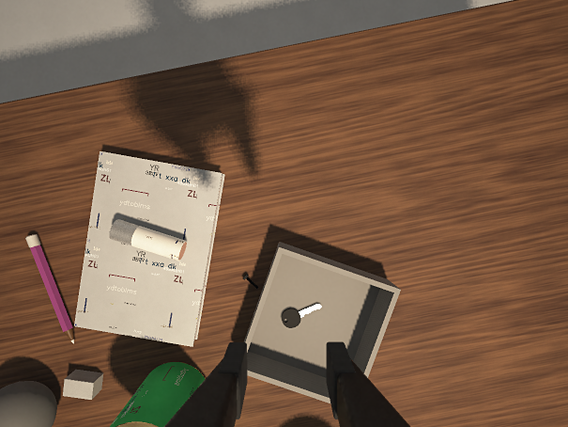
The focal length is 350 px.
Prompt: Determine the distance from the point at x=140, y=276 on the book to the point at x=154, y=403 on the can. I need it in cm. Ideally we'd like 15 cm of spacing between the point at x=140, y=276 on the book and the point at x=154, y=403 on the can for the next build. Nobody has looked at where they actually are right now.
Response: 12.1

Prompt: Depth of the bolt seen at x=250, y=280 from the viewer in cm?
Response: 36.9

